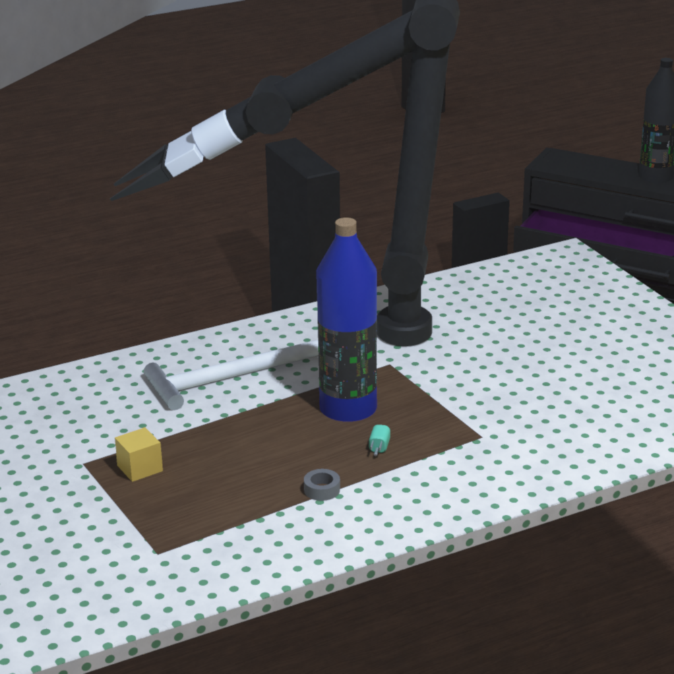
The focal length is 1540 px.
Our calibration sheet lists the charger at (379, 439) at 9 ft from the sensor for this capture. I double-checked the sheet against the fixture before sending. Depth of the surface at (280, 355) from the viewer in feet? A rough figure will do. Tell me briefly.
10 ft.
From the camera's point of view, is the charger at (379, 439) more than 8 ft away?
Yes
